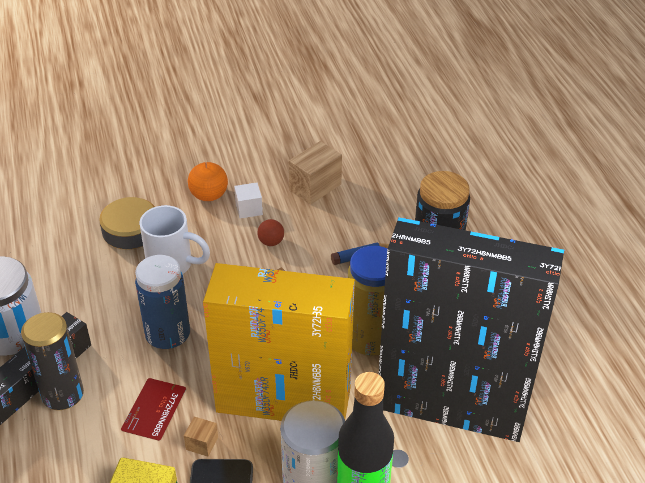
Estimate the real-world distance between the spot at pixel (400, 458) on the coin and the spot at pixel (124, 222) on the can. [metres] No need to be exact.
Around 0.5 m, point to point.
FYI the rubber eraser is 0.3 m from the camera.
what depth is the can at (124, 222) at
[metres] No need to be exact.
1.5 m from the camera.
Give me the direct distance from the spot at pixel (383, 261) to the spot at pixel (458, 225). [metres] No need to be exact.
About 0.2 m apart.
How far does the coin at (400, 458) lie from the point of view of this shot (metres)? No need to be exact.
Roughly 1.2 m.
